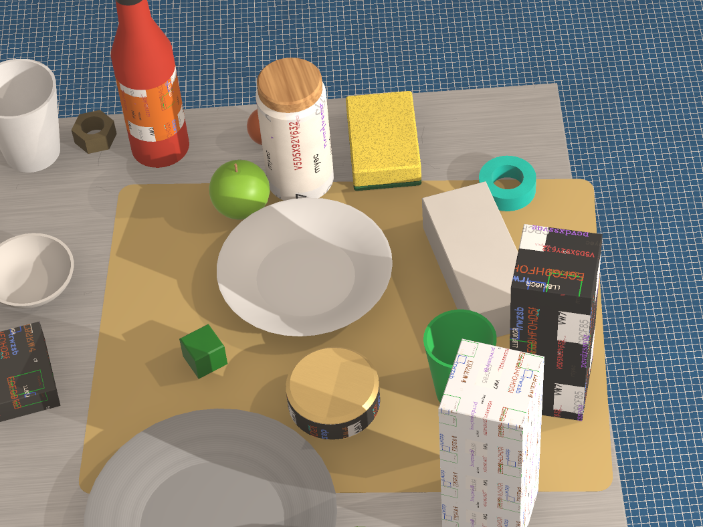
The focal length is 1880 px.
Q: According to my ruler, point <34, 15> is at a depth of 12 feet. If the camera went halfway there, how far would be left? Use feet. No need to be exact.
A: 6 feet.
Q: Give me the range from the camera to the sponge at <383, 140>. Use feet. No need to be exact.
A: 7 feet.
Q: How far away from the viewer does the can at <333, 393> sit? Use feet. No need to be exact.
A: 6 feet.
